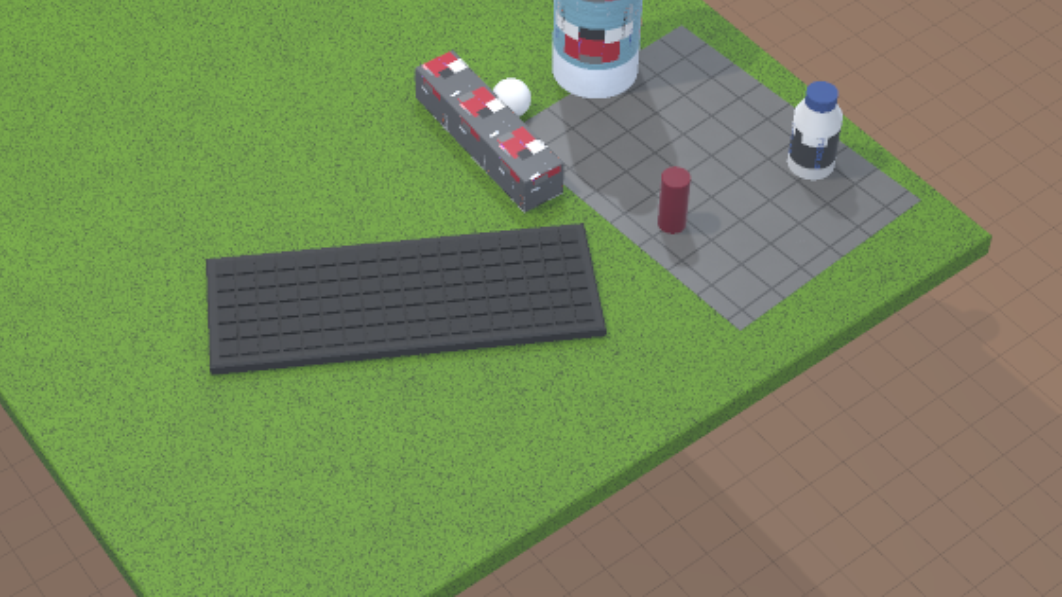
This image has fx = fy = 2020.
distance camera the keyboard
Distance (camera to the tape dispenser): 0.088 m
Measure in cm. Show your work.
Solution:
Physical size ≈ 35.5 cm
Endpoints: (208, 317), (594, 279)
Size in the image = √((594 − 208)² + (317 − 279)²) = 388 px
Depth = focal length × physical size / size in the image = 2020 × 35.5 / 388 = 184.8 cm
